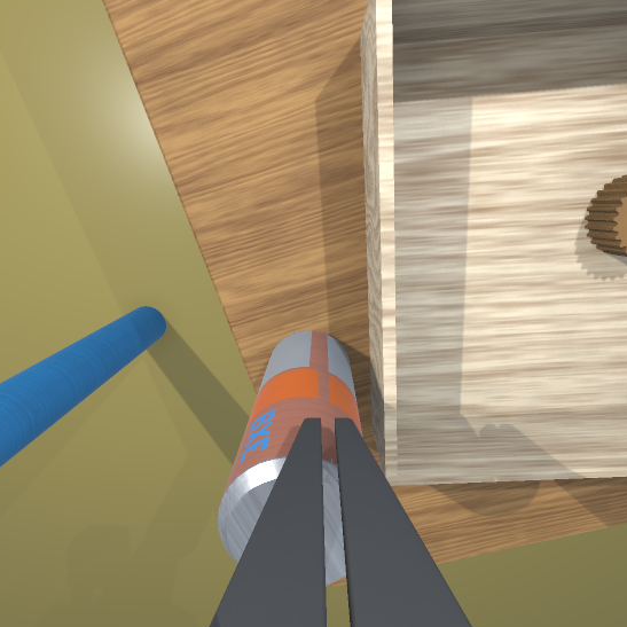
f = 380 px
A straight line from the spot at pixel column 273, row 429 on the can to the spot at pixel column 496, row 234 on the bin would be 173mm long.
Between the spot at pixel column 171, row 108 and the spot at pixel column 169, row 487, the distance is 1085mm.
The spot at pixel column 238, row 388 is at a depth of 963mm.
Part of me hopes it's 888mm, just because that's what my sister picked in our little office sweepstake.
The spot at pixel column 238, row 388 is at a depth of 963mm.
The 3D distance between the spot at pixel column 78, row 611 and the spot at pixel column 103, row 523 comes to 370mm.
